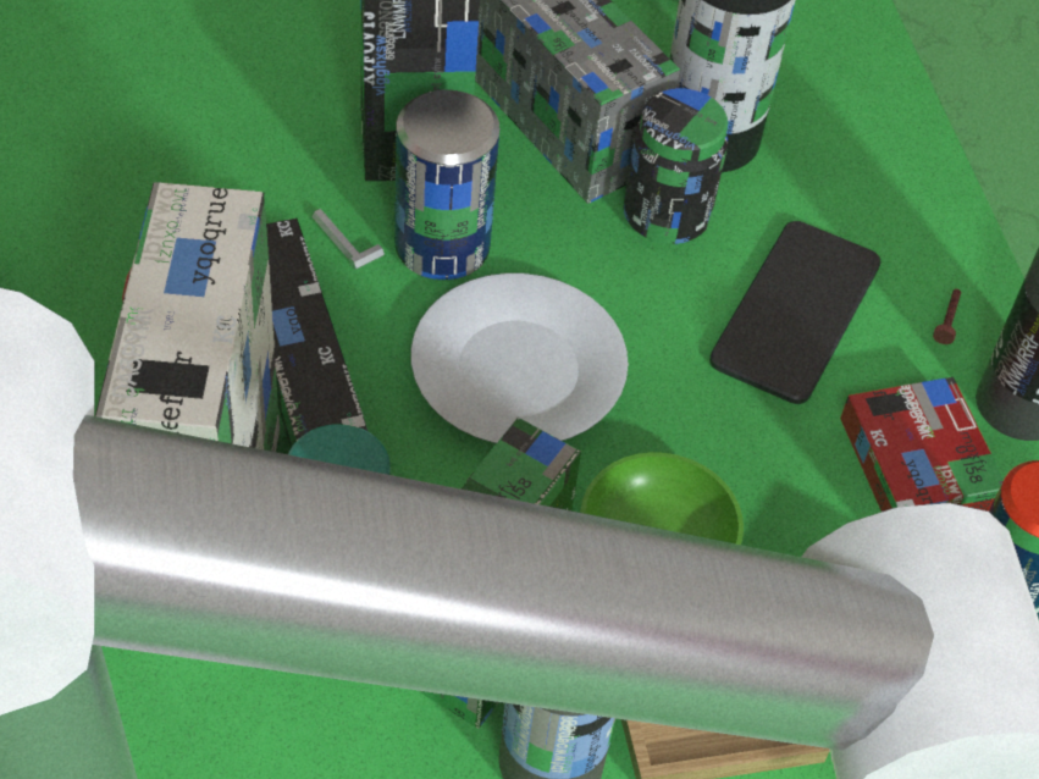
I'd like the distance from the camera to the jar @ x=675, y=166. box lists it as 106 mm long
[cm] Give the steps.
Physical size = 10.6 cm (from the question)
Opposite edges: (664, 241), (689, 90)
Size in pixels = √((689 - 664)² + (241 - 90)²) = 153 px
Focal length ≈ 1880 px
Depth = focal length · physical size / size in pixels = 1880 · 10.6 / 153 = 130.2 cm
